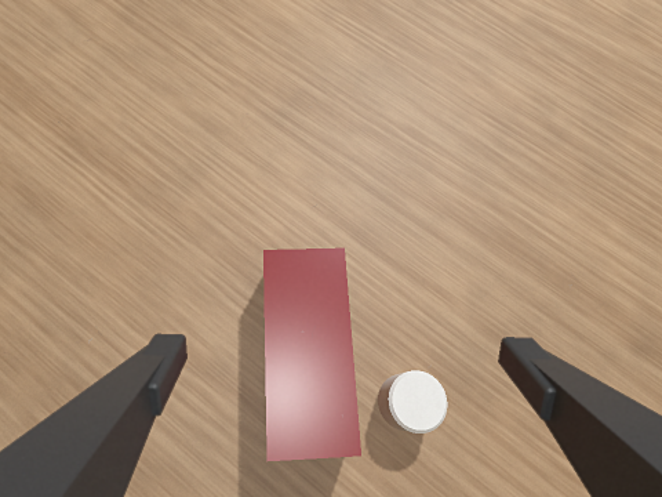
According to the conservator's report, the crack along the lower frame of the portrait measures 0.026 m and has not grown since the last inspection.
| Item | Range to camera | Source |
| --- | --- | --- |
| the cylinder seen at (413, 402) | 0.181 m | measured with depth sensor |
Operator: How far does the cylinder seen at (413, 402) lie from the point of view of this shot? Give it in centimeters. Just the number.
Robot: 18.1
